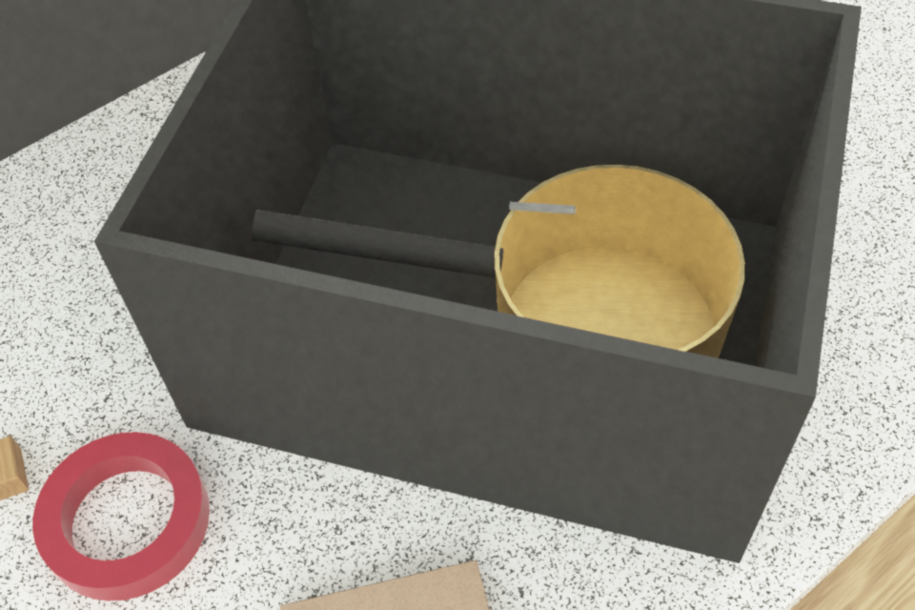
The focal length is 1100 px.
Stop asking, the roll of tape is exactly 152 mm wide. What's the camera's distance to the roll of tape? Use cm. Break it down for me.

True size ≈ 15.2 cm (given)
Opposite edges: (59, 579), (185, 452)
Apparent size = √((185 - 59)² + (579 - 452)²) = 179 px
Distance from the camera = focal length × true size / apparent size = 1100 × 15.2 / 179 = 93.4 cm
